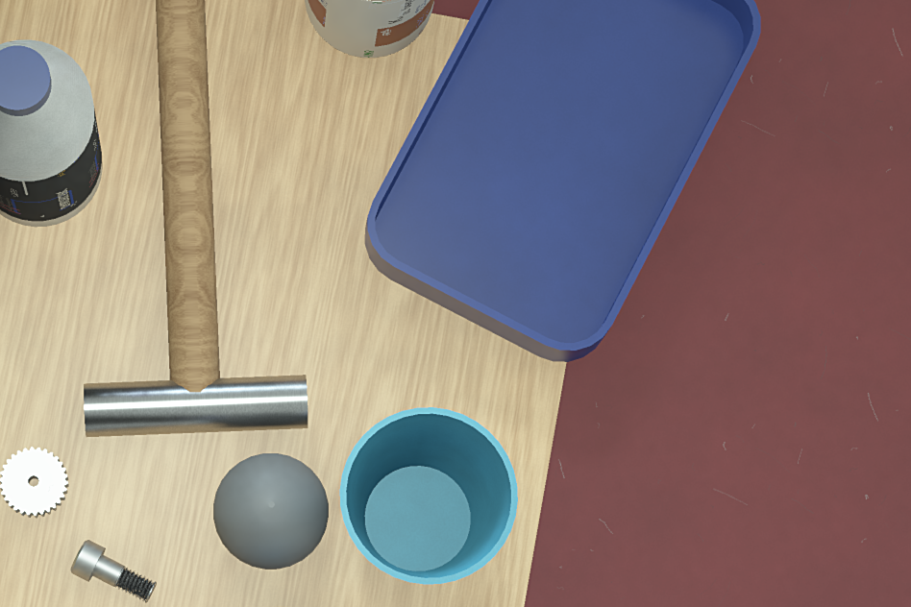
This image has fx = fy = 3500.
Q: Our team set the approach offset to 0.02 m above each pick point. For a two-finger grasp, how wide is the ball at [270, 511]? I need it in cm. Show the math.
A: Depth ≈ 169.4 cm
Opposite edges: (213, 511), (328, 511)
Size in pixels = 328 - 213 = 115 px
Physical size = depth × size in pixels / focal length = 169.4 × 115 / 3500 = 5.6 cm
